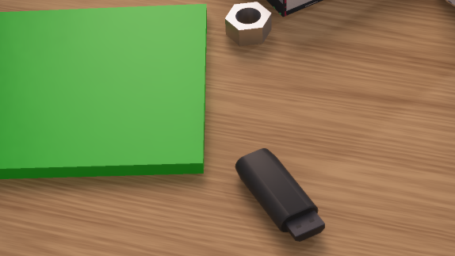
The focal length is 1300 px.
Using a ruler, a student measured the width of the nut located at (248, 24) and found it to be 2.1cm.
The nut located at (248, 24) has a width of 2.1cm.
